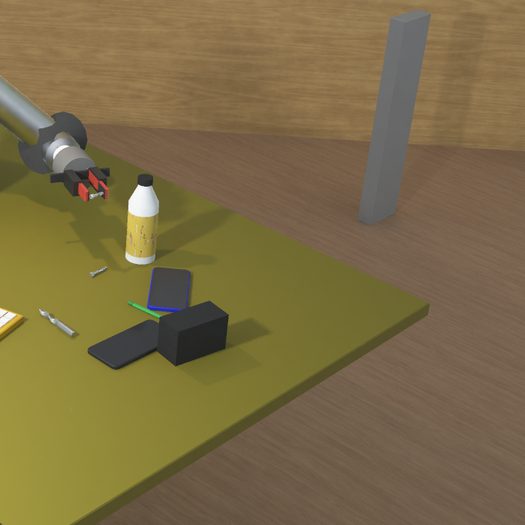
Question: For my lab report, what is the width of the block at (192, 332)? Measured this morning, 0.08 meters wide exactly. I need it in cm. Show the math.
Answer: Real span: about 8.0 cm (from the question)
So the width is 8.0 cm.
